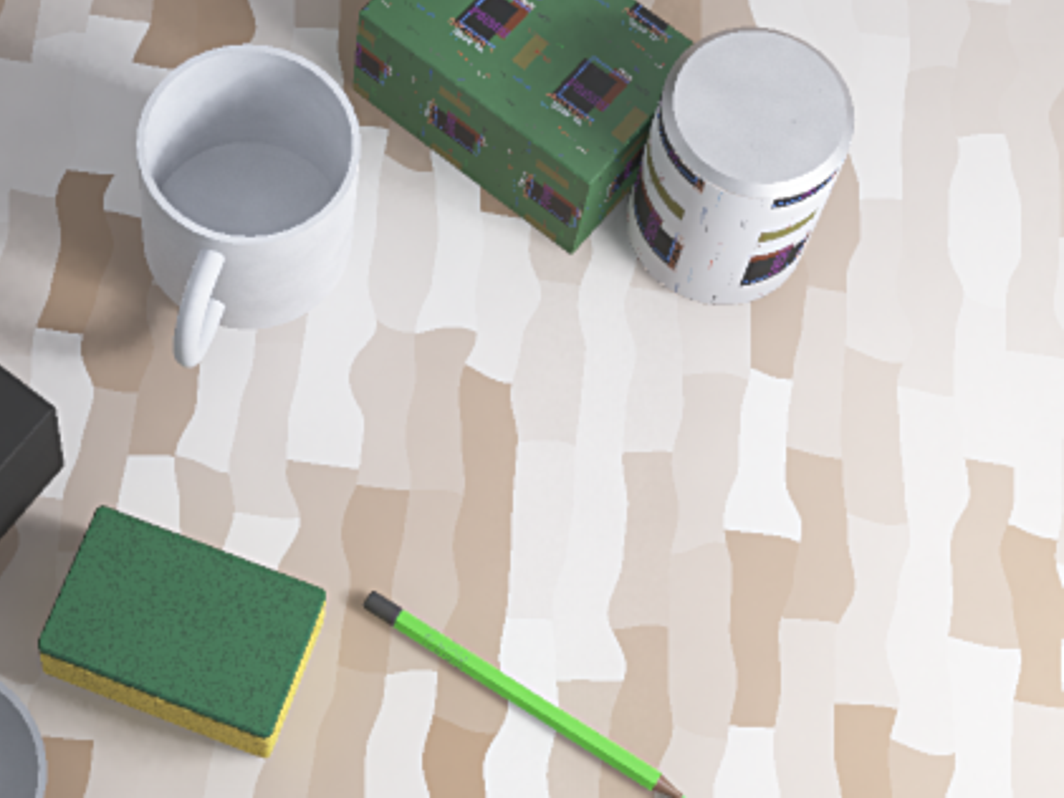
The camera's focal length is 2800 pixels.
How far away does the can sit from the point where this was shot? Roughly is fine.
~106 centimetres
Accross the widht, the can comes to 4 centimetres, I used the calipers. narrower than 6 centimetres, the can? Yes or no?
Yes
